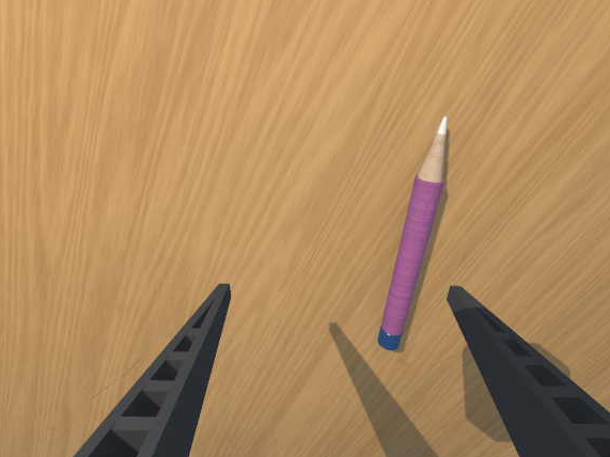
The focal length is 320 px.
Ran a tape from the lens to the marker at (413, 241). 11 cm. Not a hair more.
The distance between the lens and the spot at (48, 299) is 13.1 cm.
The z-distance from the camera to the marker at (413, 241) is 11 cm.
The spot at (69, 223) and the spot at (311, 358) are 11.1 cm apart.
